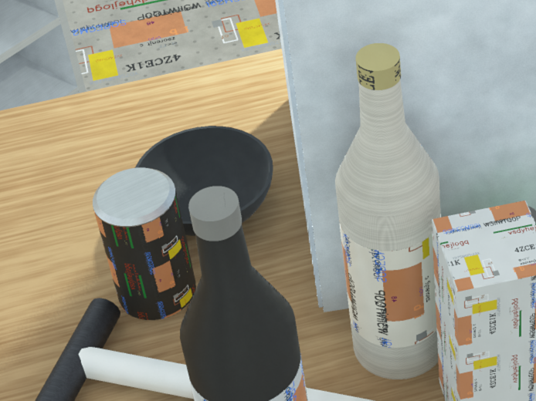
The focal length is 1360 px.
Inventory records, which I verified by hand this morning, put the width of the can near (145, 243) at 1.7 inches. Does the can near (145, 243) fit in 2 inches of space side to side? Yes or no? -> yes
